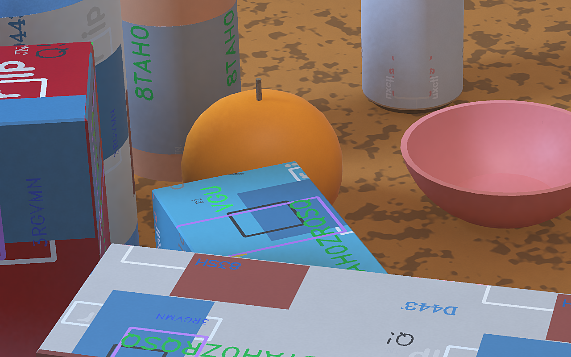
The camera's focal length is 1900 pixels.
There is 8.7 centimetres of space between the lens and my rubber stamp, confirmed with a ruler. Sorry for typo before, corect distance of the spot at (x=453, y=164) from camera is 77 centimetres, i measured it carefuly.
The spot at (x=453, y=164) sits 77 centimetres from the camera.
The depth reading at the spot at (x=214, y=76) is 76.7 centimetres.
